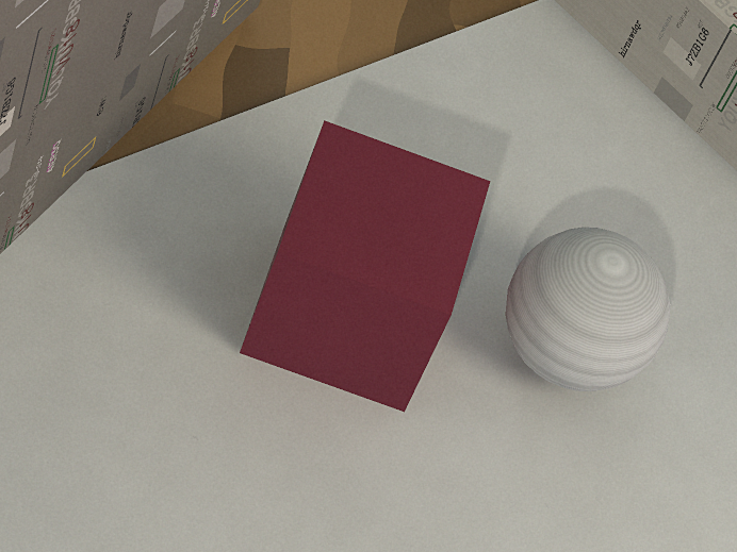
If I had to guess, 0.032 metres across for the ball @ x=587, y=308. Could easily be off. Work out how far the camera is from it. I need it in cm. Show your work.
Physical size ~ 4.2 cm
Opposite edges: (506, 308), (669, 308)
Apparent size = 669 - 506 = 163 px
Focal length ~ 2650 px
Depth = focal length * physical size / apparent size = 2650 * 4.2 / 163 = 68.3 cm
